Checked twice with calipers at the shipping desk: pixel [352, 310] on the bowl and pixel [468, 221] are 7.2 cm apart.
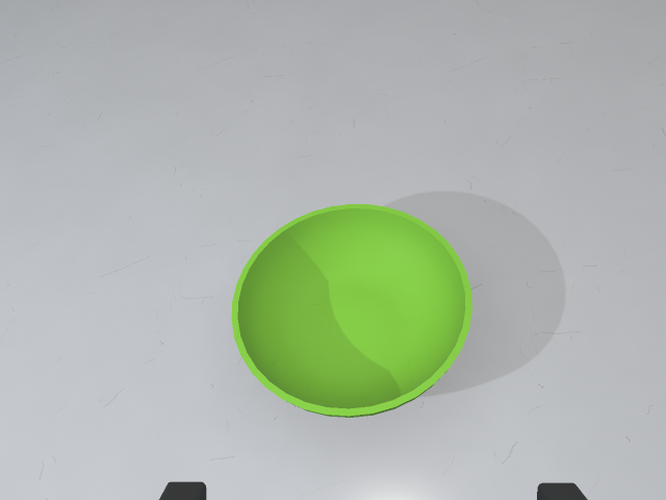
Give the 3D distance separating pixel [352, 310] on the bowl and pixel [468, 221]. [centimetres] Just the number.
7.2
